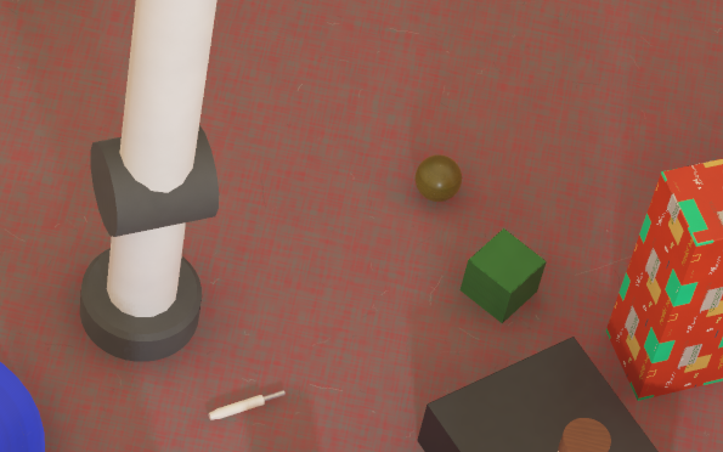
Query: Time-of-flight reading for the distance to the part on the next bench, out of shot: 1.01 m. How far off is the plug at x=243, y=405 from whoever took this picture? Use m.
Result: 2.14
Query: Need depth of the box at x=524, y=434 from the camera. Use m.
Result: 2.1
